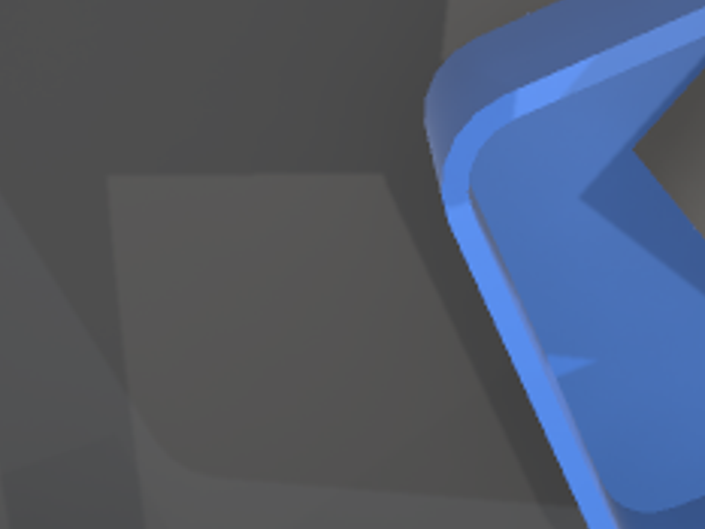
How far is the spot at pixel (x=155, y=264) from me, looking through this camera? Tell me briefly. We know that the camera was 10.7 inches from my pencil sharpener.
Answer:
Somewhere near 4.7 inches.
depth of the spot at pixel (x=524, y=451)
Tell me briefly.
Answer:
Close to 5.1 inches.
